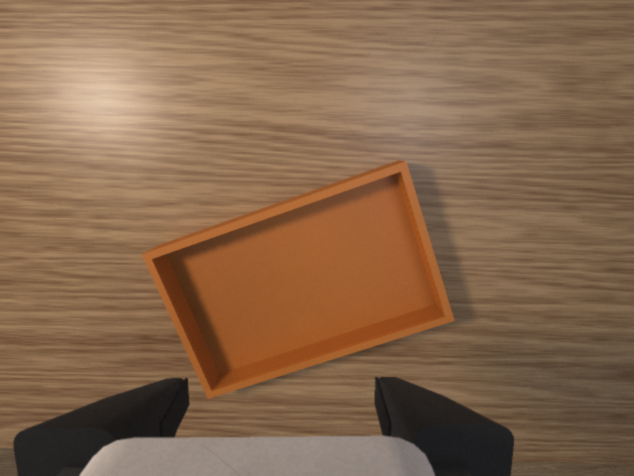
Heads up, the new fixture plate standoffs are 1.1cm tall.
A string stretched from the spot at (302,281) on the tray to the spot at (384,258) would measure 6.3cm.
